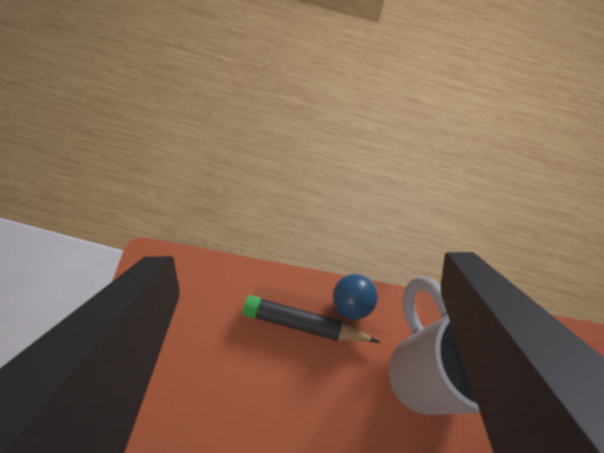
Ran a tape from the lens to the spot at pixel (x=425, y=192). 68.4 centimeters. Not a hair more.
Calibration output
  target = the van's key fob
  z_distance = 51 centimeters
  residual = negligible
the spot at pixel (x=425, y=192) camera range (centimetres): 68.4
